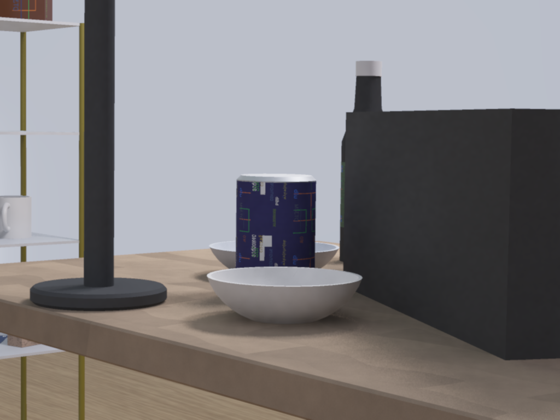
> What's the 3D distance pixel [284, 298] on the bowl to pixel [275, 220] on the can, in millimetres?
176 millimetres
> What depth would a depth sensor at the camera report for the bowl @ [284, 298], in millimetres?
922 millimetres
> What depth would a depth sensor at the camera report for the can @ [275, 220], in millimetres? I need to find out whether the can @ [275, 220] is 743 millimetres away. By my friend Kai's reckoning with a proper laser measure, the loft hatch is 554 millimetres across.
1089 millimetres
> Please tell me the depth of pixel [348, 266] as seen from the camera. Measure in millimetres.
1169 millimetres
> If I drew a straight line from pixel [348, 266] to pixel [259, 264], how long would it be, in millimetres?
112 millimetres
